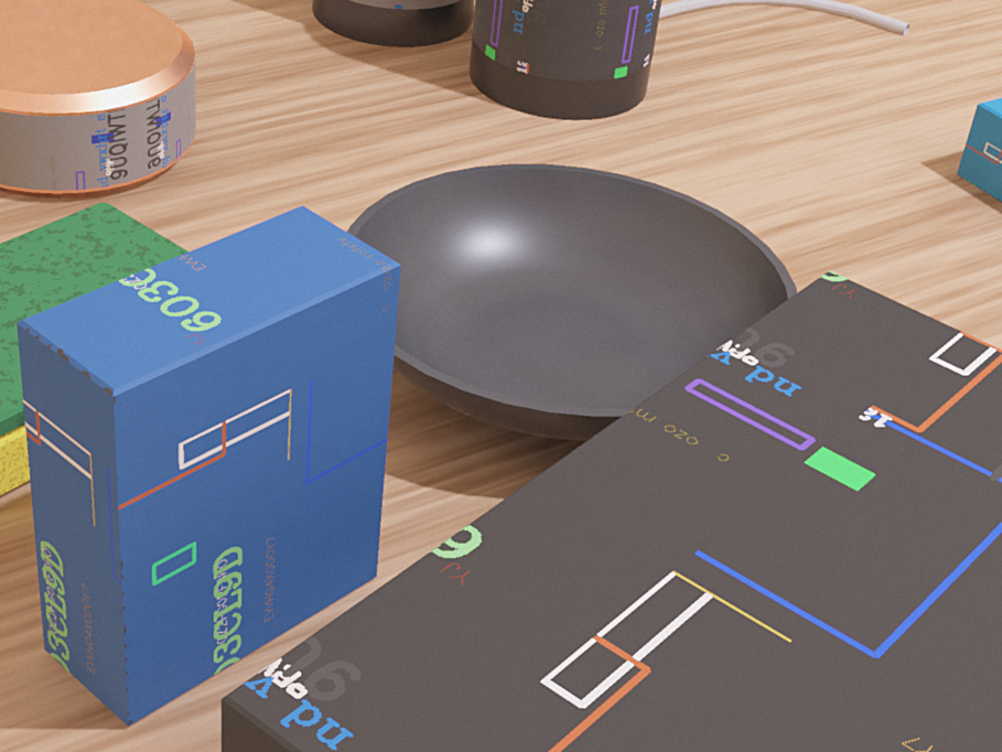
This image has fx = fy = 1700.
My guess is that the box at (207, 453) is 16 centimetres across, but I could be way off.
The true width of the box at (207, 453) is 7.8 centimetres.
